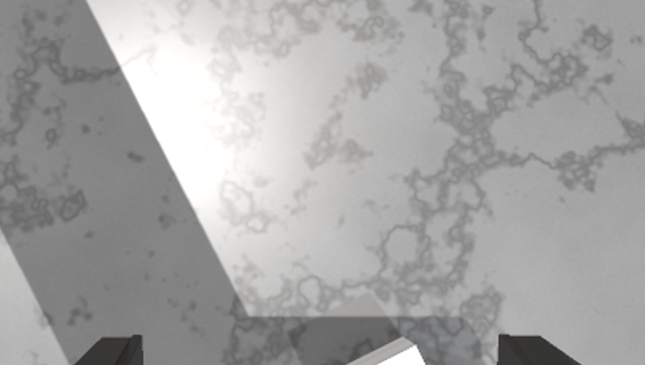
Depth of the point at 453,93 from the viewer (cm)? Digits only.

26.8

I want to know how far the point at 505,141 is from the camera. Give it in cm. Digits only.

26.9

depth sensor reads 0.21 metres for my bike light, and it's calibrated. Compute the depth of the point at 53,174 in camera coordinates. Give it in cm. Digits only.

25.3

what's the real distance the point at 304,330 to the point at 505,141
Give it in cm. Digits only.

9.1

